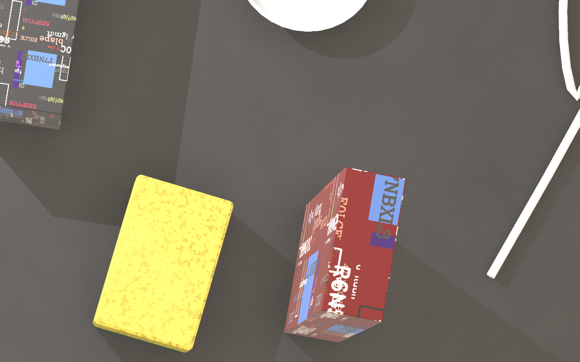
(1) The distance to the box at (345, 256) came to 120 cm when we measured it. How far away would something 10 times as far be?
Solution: 1200 cm
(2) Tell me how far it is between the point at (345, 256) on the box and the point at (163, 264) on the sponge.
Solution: 16 cm
